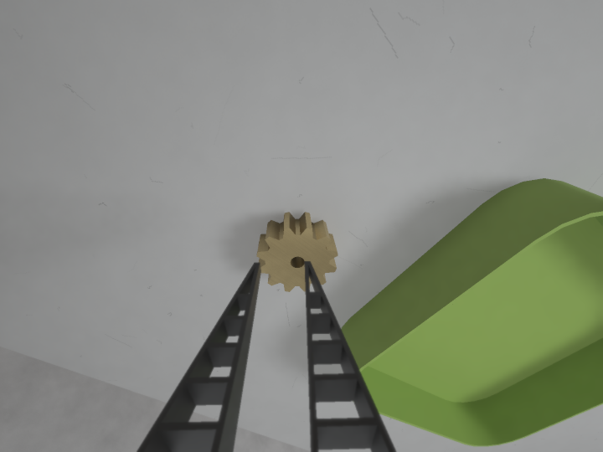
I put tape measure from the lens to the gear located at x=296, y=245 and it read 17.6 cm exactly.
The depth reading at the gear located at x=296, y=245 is 17.6 cm.
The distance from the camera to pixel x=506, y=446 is 42.2 cm.
